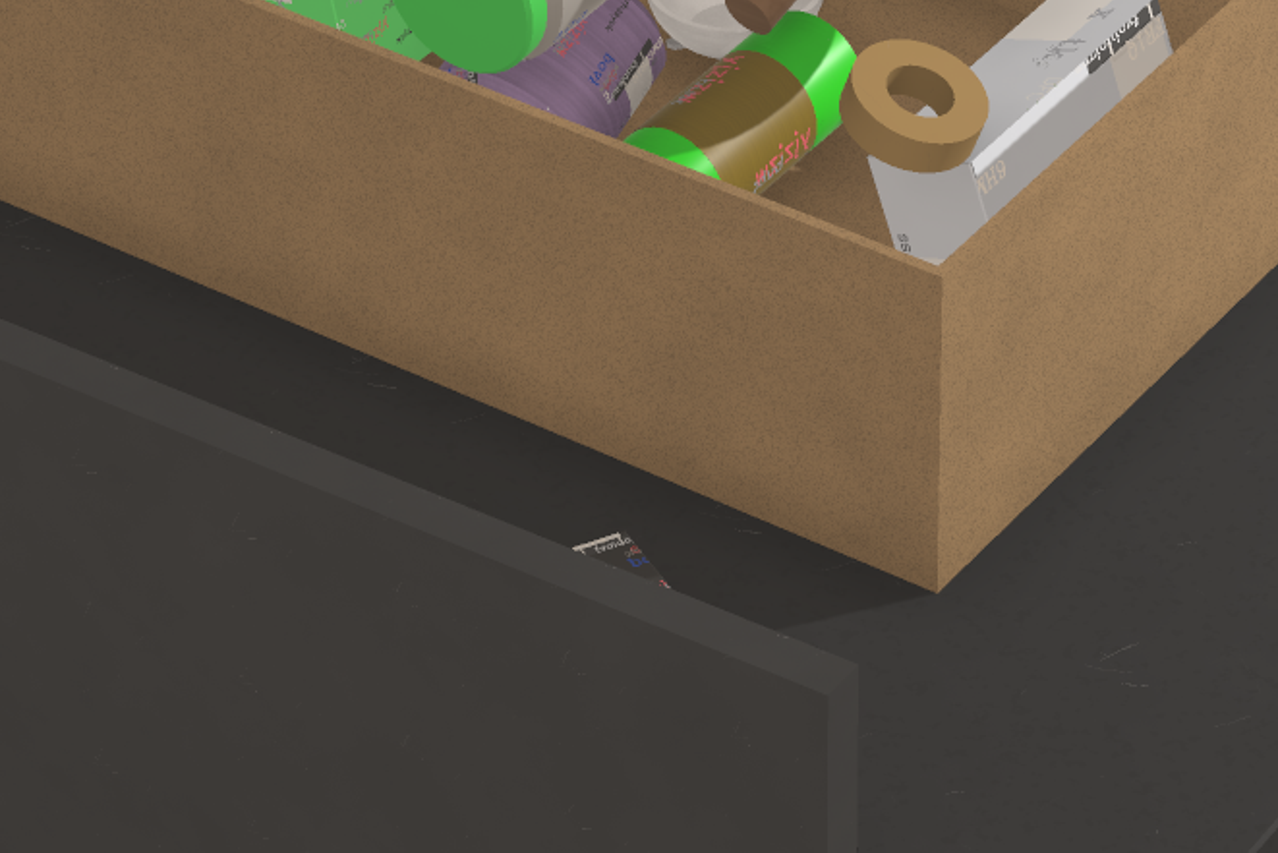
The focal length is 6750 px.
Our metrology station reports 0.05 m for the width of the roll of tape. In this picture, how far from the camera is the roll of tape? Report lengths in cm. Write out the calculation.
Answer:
True size: about 5.0 cm (given)
Edge pixels: (849, 77), (978, 135)
Size in the image = sqrt((978 - 849)^2 + (135 - 77)^2) = 141 px
Depth = focal length * true size / size in the image = 6750 * 5.0 / 141 = 239.4 cm
